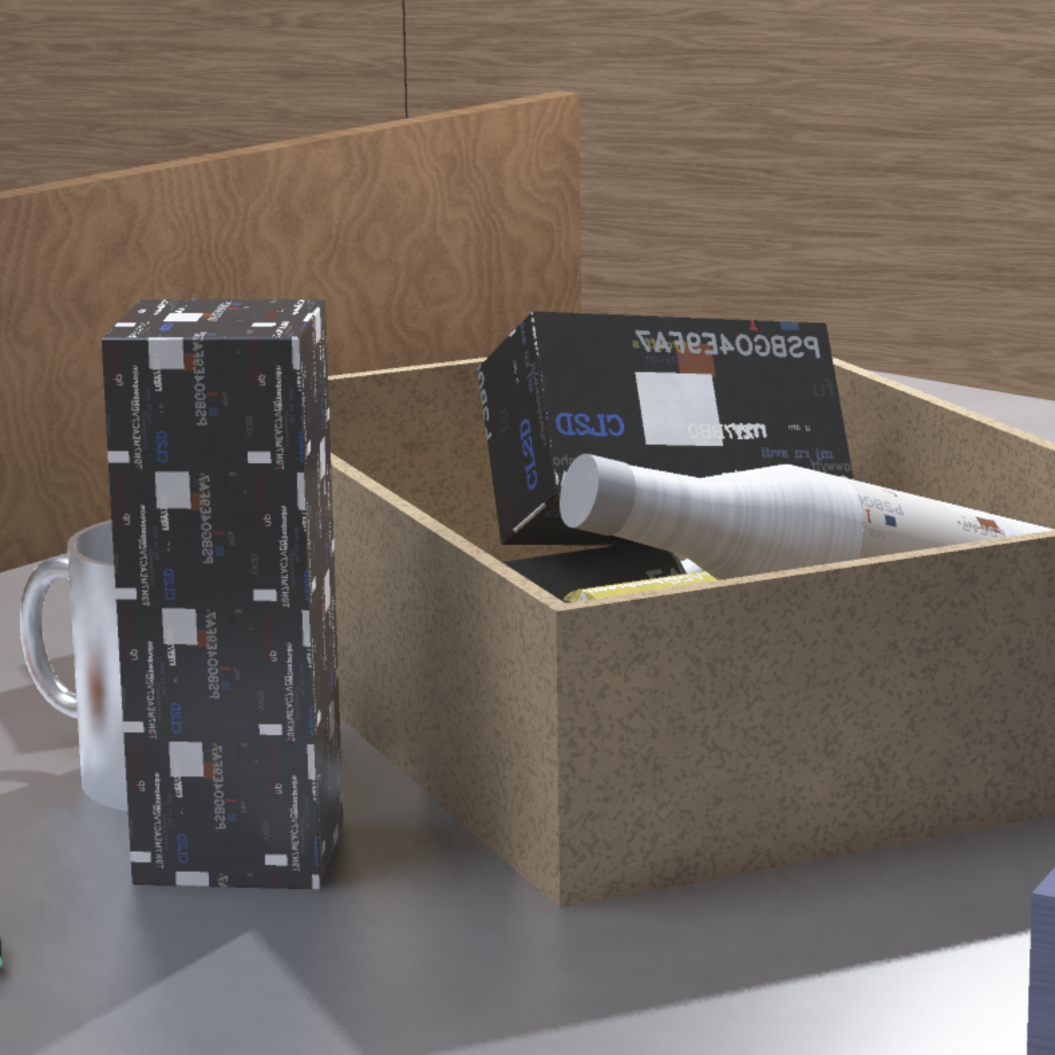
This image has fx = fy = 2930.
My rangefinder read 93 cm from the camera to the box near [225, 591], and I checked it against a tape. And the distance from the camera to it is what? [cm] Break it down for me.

Depth = 93.0 cm, as given
Answer: 93.0 cm
